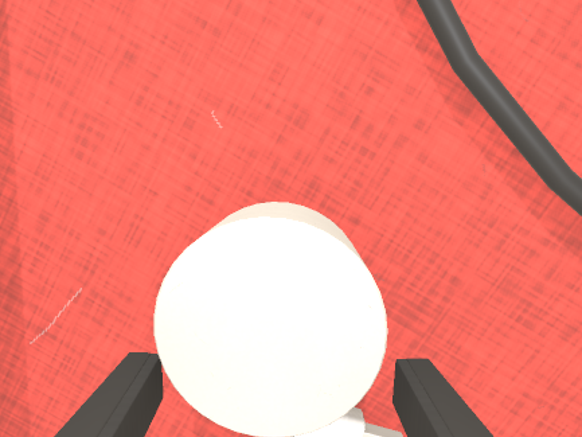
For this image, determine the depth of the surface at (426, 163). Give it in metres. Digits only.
0.097
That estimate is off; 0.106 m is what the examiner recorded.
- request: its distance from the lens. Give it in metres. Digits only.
0.106
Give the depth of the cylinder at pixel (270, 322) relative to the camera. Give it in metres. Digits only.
0.081
